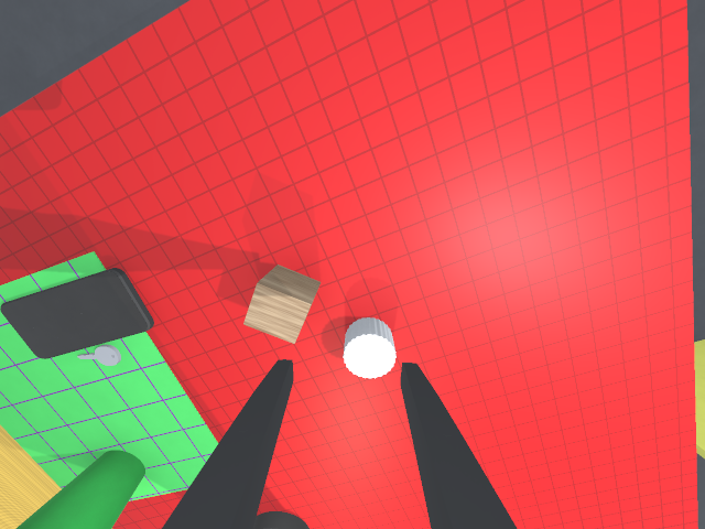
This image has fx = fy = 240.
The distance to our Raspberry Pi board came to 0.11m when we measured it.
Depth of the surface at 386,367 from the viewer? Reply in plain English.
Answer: 0.23m.
